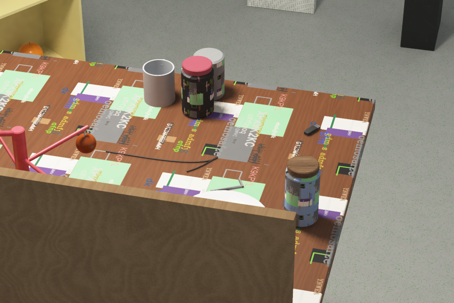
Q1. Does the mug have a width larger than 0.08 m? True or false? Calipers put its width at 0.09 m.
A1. True.

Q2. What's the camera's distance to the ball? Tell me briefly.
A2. 3.09 m.

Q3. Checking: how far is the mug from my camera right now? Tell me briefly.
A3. The camera is 3.53 m from the mug.

